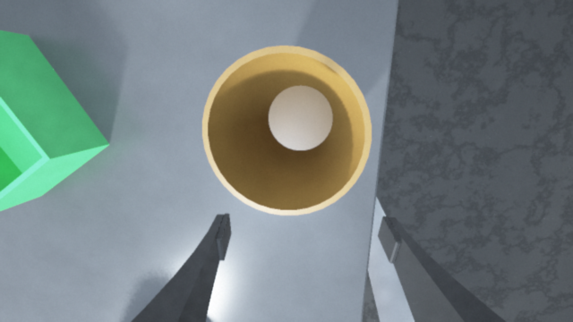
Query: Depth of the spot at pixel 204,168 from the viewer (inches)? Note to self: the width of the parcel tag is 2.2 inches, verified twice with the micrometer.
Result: 9.4
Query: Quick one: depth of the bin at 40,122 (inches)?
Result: 7.9
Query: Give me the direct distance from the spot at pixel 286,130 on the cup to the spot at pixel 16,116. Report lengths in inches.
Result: 8.1
